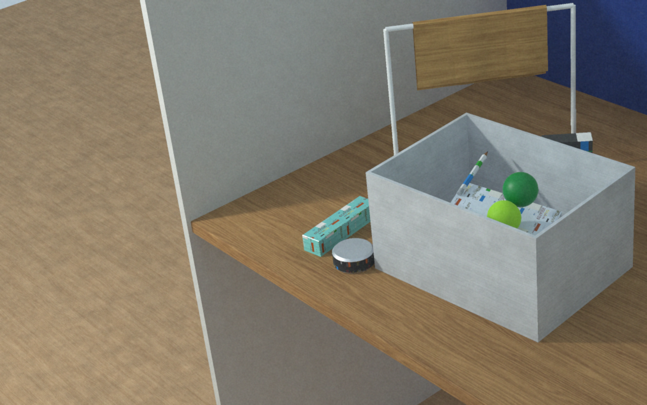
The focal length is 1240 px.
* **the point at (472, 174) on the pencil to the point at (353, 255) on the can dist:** 0.28 meters
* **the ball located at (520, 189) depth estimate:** 2.3 meters
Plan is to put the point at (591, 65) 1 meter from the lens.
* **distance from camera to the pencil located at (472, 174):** 2.43 meters
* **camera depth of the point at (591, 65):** 2.99 meters
